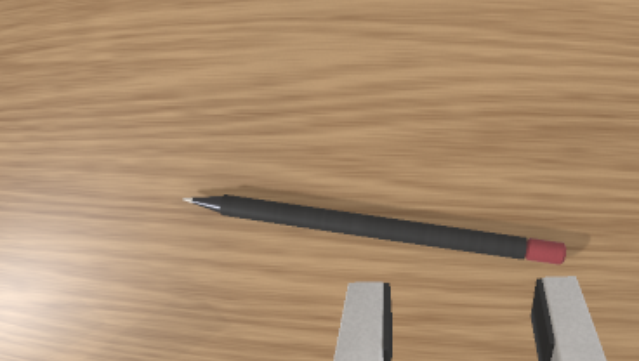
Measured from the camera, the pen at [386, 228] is 199 mm away.
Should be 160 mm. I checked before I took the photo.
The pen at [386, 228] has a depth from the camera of 160 mm.
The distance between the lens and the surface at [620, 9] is 140 mm.
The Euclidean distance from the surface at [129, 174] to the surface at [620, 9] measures 137 mm.
